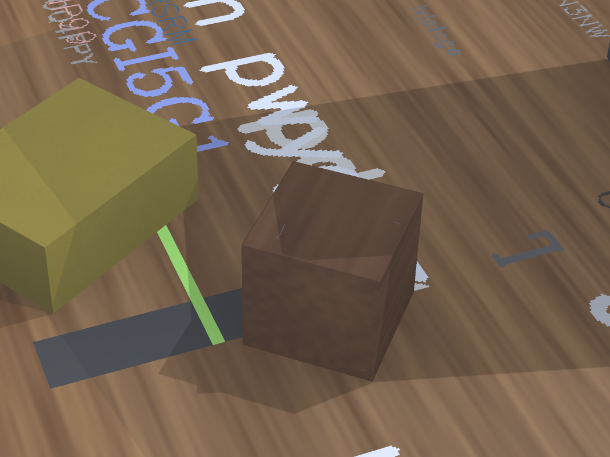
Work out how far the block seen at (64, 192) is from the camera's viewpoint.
approximately 0.331m
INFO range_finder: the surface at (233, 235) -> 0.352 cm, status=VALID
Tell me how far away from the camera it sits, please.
About 0.352m, going by the photo. Is 0.352 cm a typo?
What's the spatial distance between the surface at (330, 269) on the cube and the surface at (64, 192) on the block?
approximately 0.07m
